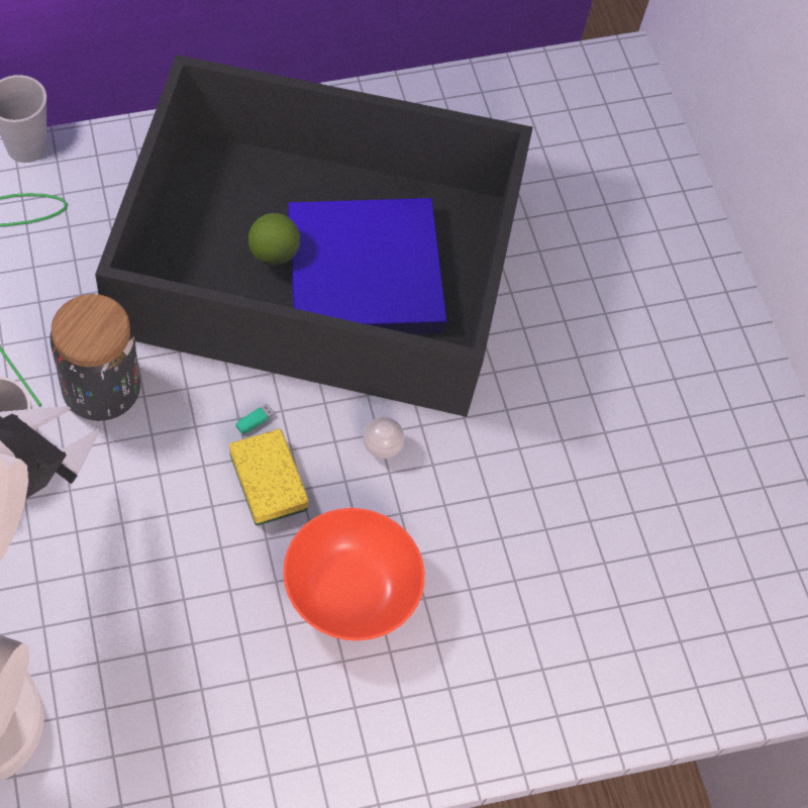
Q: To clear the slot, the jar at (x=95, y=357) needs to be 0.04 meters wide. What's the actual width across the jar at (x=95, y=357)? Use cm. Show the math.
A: Depth ≈ 143.8 cm
Edge pixels: (54, 364), (135, 350)
Span in pixels = sqrt((135 - 54)^2 + (364 - 350)^2) = 82 px
Focal length ≈ 1450 px
True span = depth * span in pixels / focal length = 143.8 * 82 / 1450 = 8.1 cm
